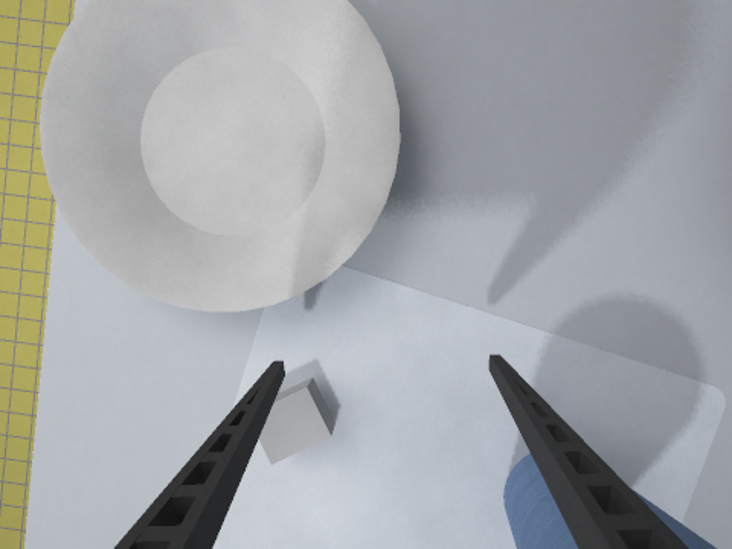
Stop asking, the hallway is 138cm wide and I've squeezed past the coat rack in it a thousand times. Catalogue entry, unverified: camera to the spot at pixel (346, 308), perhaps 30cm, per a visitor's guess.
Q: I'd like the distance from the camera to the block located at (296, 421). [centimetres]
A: The block located at (296, 421) is at a depth of 15cm.
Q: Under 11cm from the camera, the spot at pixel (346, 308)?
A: nope
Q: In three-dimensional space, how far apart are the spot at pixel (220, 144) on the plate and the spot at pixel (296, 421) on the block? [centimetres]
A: Taking depth into account, the spot at pixel (220, 144) on the plate and the spot at pixel (296, 421) on the block are 13cm apart.
